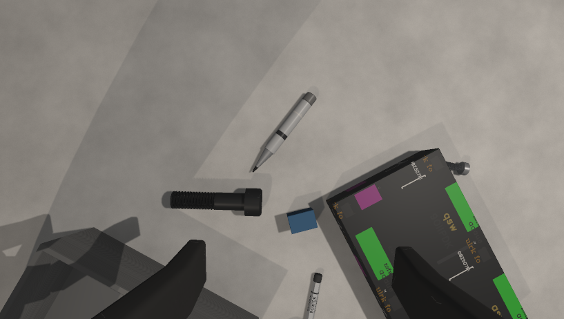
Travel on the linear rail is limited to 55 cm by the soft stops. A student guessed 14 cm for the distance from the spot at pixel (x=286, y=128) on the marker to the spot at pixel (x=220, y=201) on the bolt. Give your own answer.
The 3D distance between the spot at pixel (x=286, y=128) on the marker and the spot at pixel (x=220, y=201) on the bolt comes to 11 cm.
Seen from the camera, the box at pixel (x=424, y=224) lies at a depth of 32 cm.
